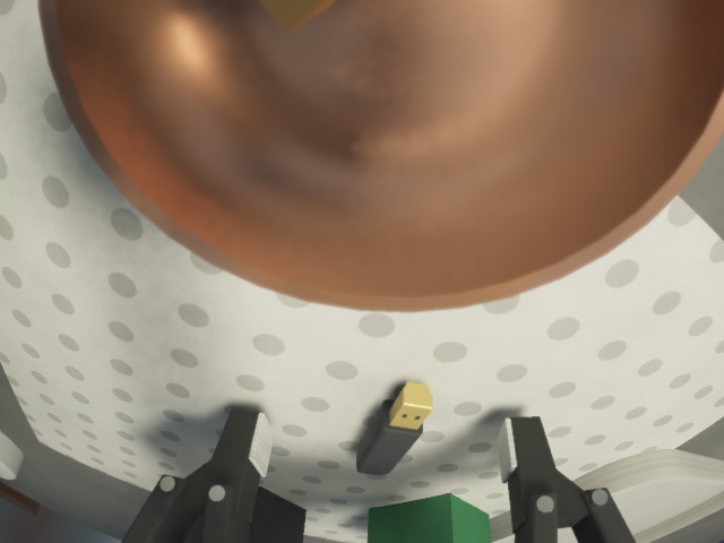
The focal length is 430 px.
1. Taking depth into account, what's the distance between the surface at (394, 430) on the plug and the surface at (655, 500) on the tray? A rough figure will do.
0.2 m.
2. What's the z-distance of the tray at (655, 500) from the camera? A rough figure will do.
0.19 m.
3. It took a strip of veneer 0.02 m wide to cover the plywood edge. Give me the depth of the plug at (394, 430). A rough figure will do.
0.11 m.
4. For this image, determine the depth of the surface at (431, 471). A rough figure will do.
0.15 m.
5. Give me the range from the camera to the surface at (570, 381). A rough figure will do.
0.11 m.
